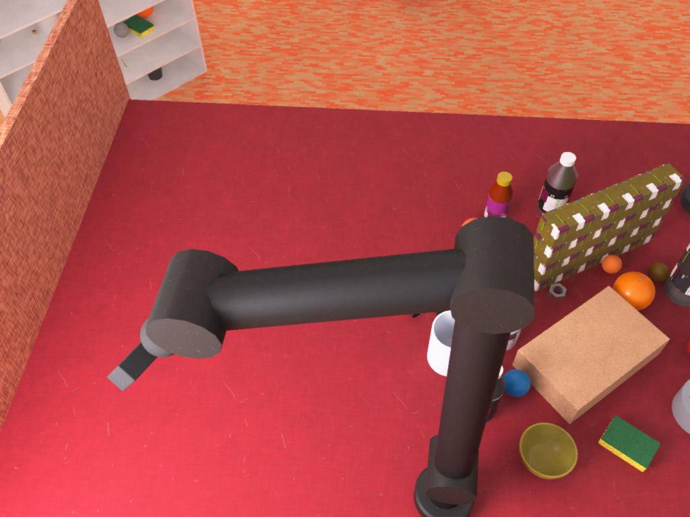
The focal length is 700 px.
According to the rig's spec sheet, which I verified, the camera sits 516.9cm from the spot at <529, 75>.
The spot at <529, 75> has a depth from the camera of 516.9cm.
